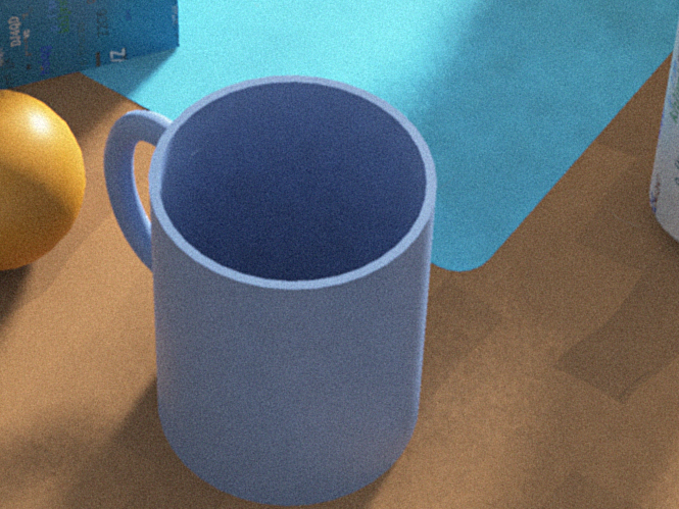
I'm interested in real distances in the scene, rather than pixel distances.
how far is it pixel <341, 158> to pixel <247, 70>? About 5.6 inches.
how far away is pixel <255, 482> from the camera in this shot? About 34.6 inches.
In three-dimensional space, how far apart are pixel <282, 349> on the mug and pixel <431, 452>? About 3.9 inches.
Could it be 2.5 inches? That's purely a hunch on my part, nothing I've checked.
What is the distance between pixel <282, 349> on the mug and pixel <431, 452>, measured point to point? About 3.9 inches.
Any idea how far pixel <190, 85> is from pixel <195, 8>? About 1.6 inches.
